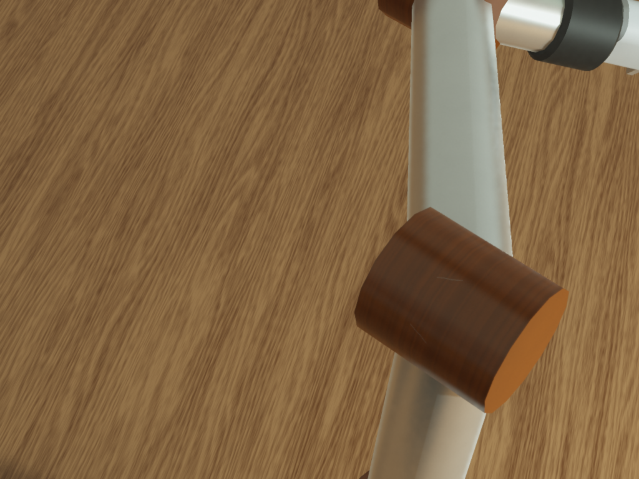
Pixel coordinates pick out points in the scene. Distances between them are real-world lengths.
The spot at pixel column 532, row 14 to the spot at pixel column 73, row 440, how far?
about 0.488 m

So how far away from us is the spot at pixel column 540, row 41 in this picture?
about 0.789 m

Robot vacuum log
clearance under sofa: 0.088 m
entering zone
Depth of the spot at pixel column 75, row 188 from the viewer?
about 1.124 m

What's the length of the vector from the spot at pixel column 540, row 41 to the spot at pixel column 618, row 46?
about 0.059 m

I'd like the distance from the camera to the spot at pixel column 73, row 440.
about 0.951 m

